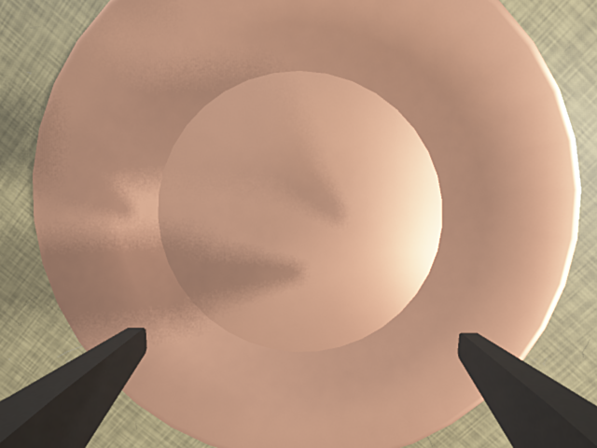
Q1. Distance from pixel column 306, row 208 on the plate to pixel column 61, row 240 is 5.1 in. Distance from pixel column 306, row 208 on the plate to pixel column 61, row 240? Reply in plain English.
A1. I get 5.1 in.

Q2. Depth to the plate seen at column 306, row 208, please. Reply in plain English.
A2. That's 8.1 in.

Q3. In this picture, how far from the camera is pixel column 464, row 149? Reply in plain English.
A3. It's 7.5 in away.

